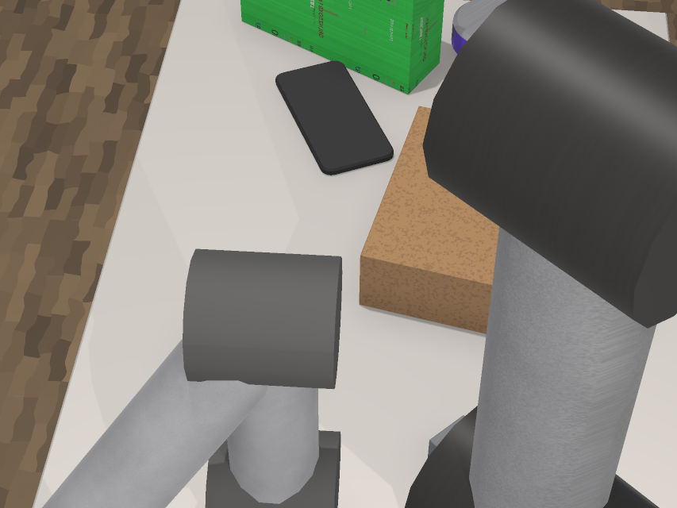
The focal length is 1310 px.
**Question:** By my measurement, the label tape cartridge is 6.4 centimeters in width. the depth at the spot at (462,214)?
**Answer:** About 115.5 centimeters.

